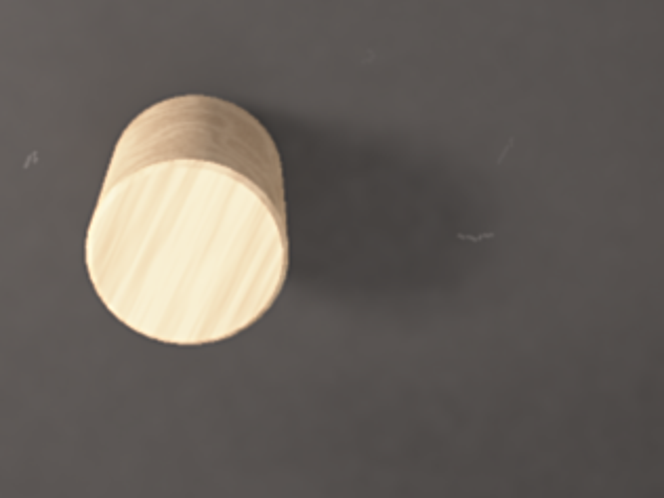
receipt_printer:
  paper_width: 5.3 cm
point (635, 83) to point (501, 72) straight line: 2.2 cm.
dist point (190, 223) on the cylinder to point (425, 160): 5 cm.
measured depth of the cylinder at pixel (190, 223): 15.7 cm.
